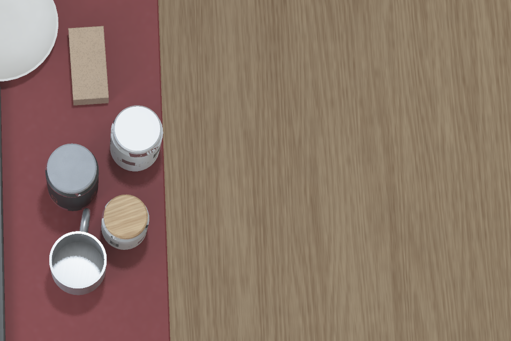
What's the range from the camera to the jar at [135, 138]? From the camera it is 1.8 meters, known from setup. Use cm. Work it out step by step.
Distance ~ 180.0 cm, as given
There's nothing to calculate: the depth is 180.0 cm.
